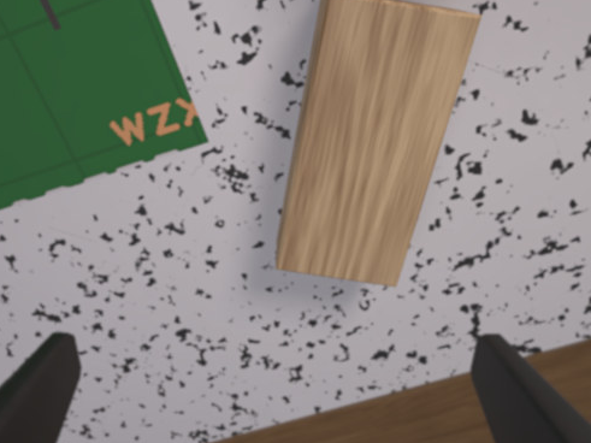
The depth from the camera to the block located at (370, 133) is 186 millimeters.
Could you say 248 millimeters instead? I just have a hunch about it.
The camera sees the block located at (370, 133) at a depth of 186 millimeters.
